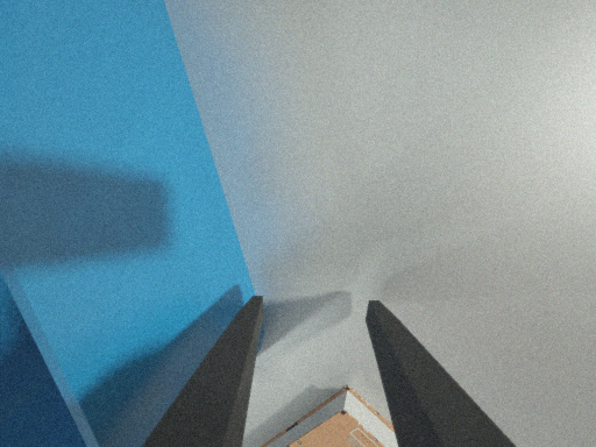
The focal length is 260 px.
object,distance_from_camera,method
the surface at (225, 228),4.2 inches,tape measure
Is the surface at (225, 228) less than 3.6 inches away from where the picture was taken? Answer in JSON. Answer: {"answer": false}
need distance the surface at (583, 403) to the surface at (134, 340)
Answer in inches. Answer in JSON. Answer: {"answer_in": 5.6}
